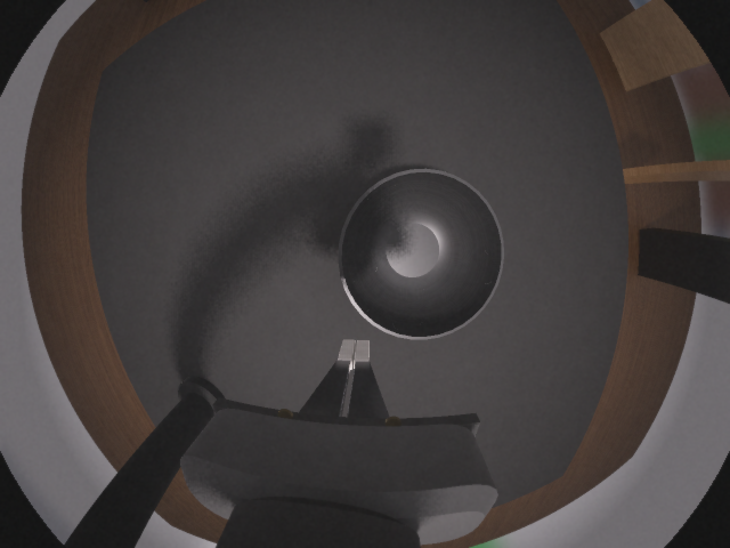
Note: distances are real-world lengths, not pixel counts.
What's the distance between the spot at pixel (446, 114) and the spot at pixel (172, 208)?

about 35.8 centimetres

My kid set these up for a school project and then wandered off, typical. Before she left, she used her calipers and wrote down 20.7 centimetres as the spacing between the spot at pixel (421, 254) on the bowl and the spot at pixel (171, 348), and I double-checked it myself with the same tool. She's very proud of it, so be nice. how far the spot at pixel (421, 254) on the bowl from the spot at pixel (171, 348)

20.7 centimetres

